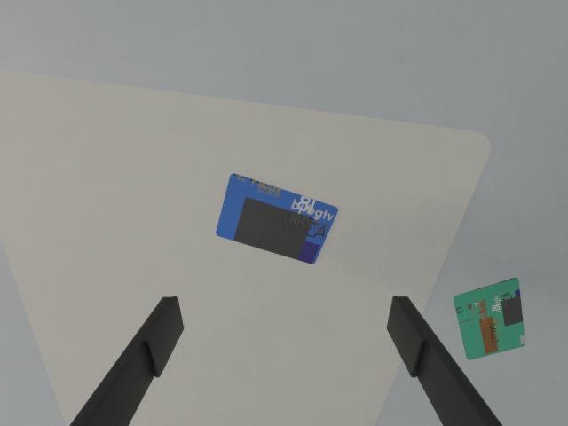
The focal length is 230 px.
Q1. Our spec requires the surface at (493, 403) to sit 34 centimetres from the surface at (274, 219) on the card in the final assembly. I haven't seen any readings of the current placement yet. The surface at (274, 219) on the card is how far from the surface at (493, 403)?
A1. 32 centimetres.

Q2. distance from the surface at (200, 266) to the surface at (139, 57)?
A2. 16 centimetres.

